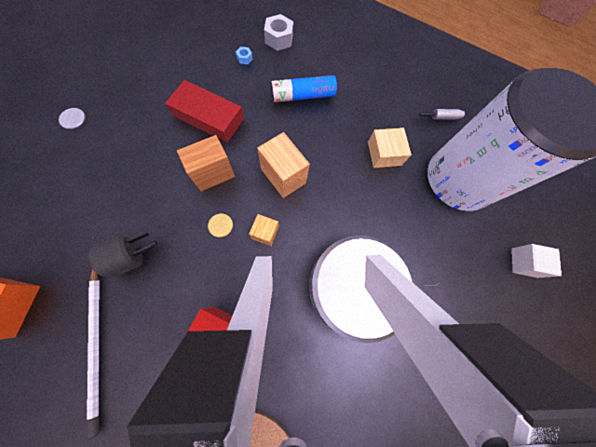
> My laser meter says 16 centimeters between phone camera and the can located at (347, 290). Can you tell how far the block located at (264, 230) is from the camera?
Approx. 18 centimeters.
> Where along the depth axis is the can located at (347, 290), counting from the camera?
16 centimeters.
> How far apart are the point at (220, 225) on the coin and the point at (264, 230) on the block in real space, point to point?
Approx. 3.8 centimeters.
